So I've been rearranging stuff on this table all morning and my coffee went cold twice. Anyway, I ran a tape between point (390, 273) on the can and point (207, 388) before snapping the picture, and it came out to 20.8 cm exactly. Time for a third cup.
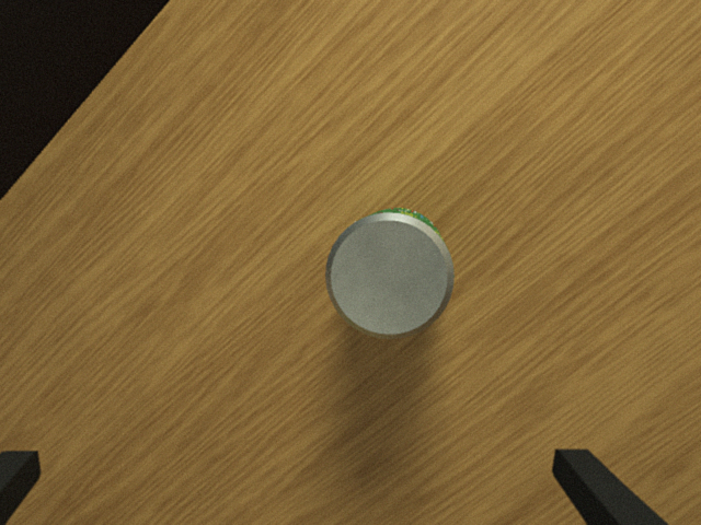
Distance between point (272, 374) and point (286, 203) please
12.9 cm

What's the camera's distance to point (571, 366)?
35.4 cm

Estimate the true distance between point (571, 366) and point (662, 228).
10.7 cm

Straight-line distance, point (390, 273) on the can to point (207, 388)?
20.8 cm

